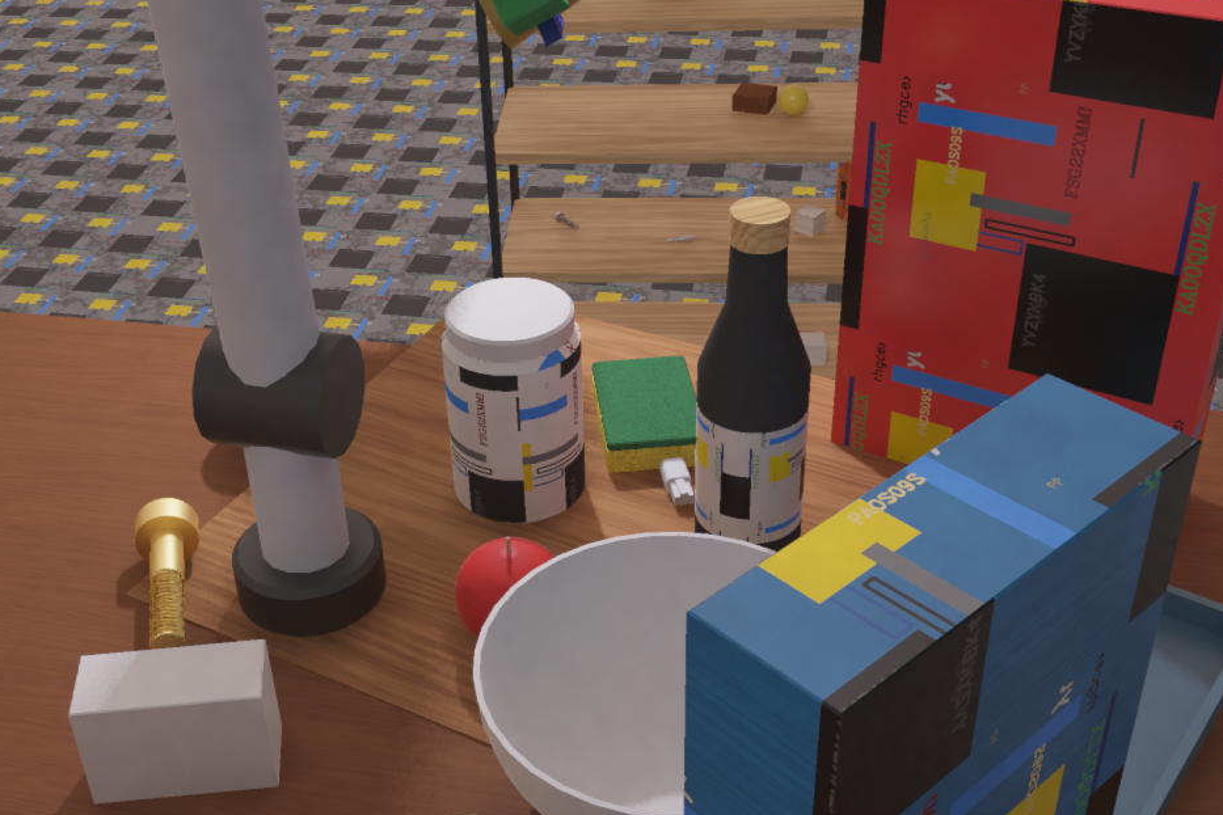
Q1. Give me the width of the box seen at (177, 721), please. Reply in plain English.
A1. The span of the box seen at (177, 721) from edge to edge is 10cm.

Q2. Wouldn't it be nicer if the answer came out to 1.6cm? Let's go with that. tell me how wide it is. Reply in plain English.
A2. The physical width of the box seen at (177, 721) comes out to 10cm.

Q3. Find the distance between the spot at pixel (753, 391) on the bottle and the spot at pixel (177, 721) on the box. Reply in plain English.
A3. The 3D distance between the spot at pixel (753, 391) on the bottle and the spot at pixel (177, 721) on the box comes to 33.5cm.

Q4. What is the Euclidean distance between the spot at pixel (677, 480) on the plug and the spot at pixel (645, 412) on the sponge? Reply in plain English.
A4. The 3D distance between the spot at pixel (677, 480) on the plug and the spot at pixel (645, 412) on the sponge comes to 6.1cm.

